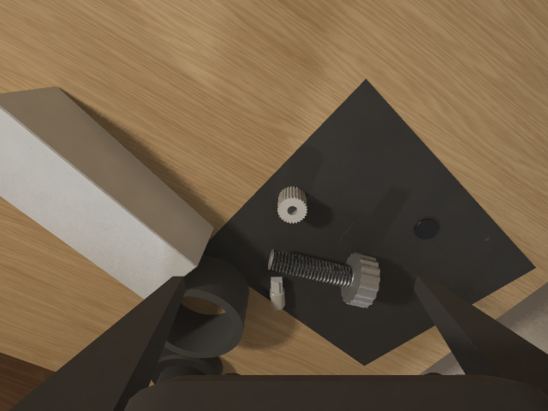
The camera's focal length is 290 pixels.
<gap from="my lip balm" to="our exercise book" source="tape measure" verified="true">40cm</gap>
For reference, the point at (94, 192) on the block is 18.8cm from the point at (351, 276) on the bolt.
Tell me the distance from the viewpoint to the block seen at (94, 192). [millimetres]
174 mm.
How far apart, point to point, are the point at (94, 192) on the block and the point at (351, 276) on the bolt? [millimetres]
188 mm.
